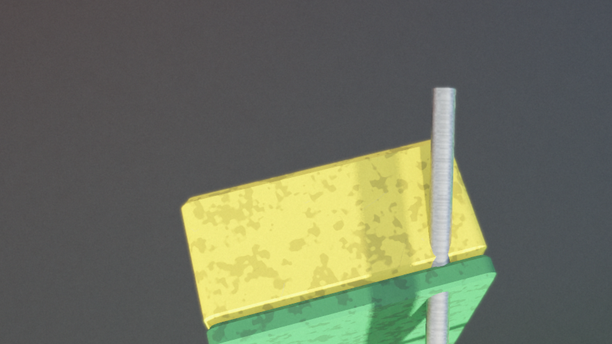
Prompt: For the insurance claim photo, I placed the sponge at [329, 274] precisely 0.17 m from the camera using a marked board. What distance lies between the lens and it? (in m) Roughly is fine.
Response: 0.17

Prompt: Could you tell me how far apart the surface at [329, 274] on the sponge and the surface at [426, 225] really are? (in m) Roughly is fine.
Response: 0.02

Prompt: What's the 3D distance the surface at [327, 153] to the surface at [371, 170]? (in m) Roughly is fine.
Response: 1.06

